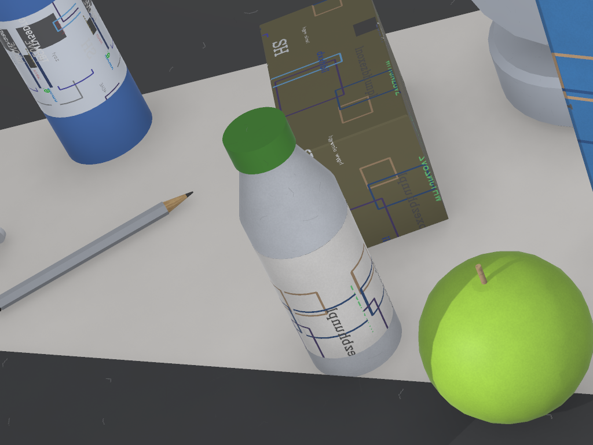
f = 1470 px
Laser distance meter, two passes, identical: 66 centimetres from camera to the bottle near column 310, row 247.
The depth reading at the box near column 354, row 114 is 74 centimetres.
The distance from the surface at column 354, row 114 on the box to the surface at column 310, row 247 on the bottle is 11 centimetres.
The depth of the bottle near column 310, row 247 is 66 centimetres.
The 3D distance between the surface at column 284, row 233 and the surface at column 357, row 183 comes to 11 centimetres.
